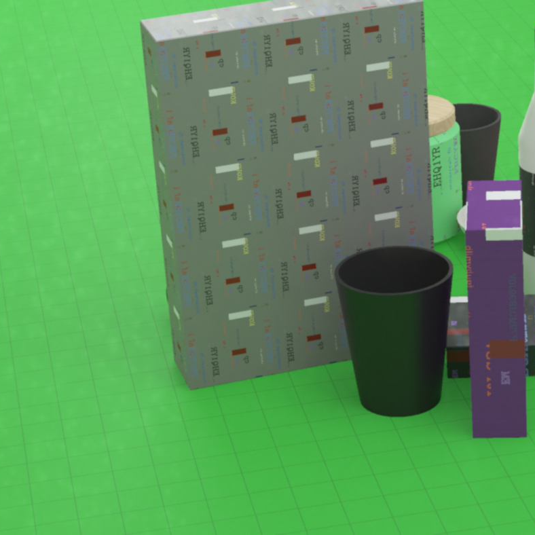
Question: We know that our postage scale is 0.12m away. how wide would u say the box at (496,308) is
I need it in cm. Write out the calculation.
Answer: Depth ≈ 148.3 cm
Edges: (467, 309), (524, 308)
Size in pixels = √((524 − 467)² + (309 − 308)²) = 57 px
Focal length ≈ 2070 px
Actual size = depth × size in pixels / focal length = 148.3 × 57 / 2070 = 4.1 cm
